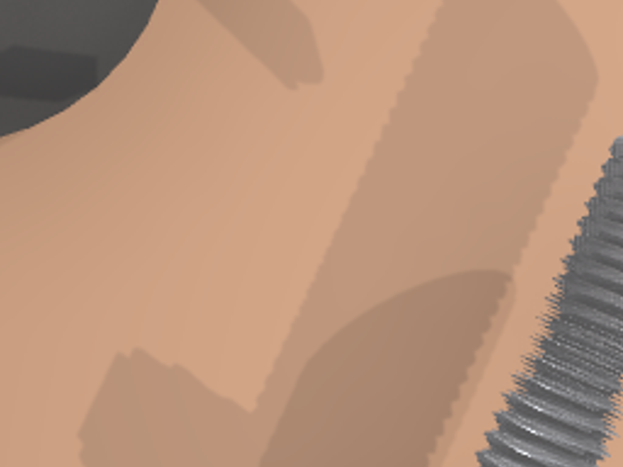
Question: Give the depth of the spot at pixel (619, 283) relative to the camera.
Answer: Roughly 11.3 centimetres from the viewpoint.

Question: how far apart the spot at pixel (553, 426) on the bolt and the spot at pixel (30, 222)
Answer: Around 10.9 centimetres, point to point.

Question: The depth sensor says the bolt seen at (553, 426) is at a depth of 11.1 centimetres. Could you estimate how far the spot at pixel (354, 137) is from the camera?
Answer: The depth is 15.5 centimetres.

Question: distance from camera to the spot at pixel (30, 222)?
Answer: The camera is 16.7 centimetres from the spot at pixel (30, 222).

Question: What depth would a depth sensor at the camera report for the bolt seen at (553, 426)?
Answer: It's 11.1 centimetres away.

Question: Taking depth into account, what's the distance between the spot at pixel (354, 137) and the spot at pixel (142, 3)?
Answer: I get 4.8 centimetres.

